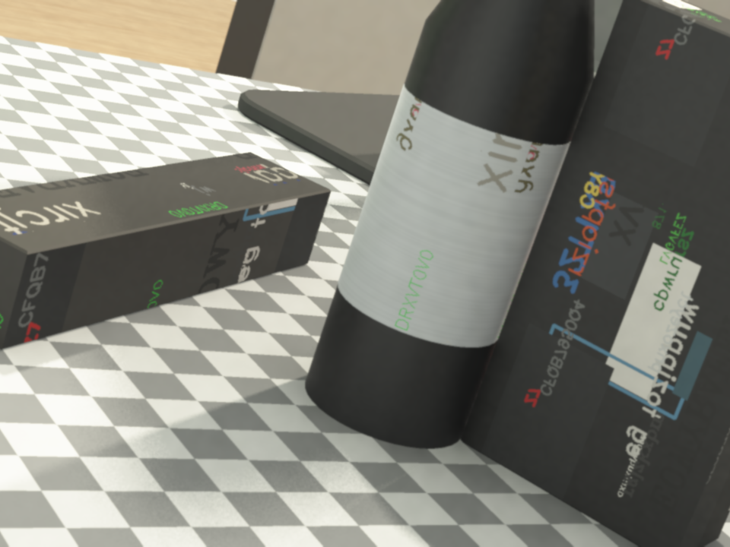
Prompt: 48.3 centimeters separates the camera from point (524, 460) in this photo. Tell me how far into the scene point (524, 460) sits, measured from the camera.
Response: 48.3 centimeters

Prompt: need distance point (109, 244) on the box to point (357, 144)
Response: 28.6 centimeters

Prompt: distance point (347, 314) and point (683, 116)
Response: 10.9 centimeters

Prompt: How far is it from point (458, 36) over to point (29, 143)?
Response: 23.7 centimeters

